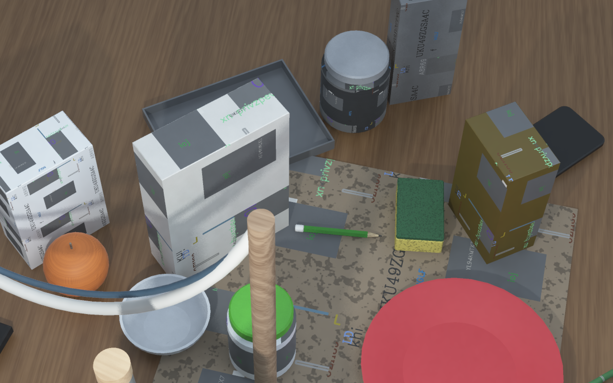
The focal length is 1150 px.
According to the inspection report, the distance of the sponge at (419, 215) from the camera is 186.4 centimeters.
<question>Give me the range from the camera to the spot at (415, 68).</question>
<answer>~199.3 centimeters</answer>
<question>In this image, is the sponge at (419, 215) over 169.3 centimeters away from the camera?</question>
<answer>yes</answer>
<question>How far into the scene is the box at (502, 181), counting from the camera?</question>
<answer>~169.9 centimeters</answer>
